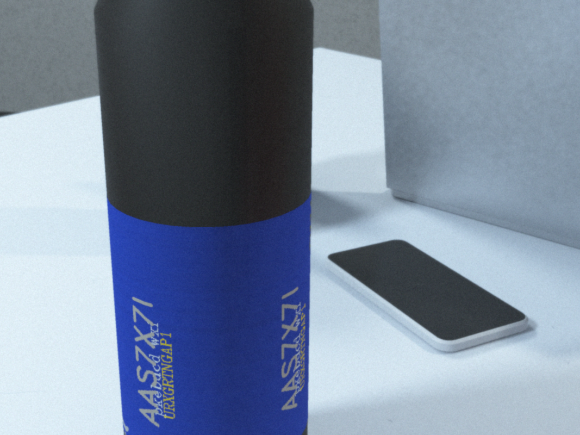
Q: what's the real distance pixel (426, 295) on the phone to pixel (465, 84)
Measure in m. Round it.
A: 0.19 m.
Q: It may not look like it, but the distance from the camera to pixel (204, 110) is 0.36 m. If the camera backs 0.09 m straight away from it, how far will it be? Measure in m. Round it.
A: 0.45 m.
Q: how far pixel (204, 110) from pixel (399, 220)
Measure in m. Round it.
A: 0.46 m.
